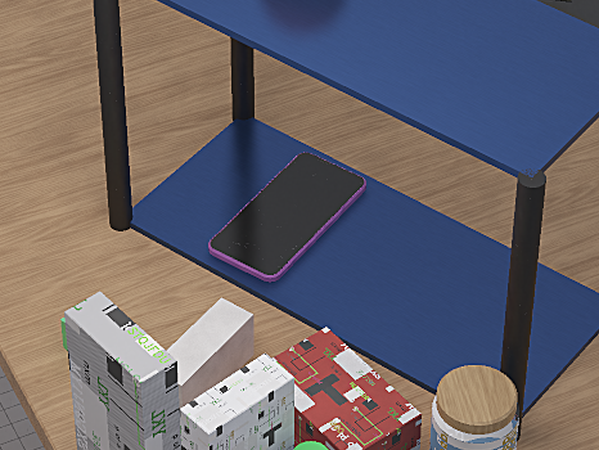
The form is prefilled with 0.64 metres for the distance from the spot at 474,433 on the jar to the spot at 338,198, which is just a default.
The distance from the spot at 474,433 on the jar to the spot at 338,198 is 0.38 metres.
